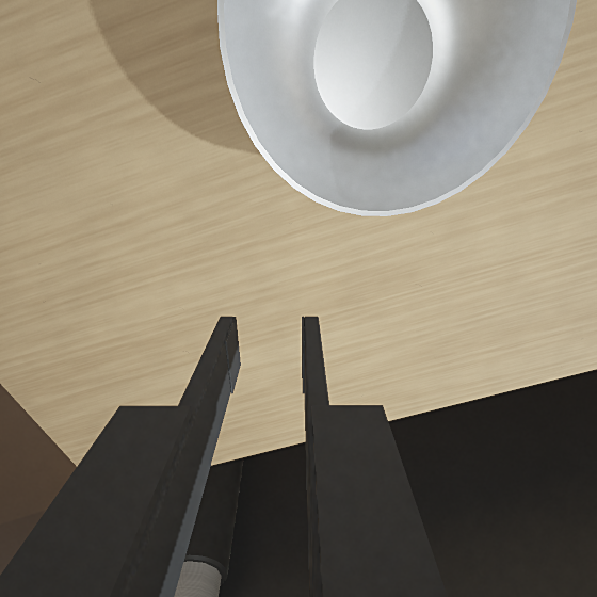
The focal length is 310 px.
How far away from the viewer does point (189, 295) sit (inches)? About 10 in
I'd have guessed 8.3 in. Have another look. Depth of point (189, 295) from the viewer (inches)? About 10 in
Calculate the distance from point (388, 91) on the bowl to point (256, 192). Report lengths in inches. About 4.2 in
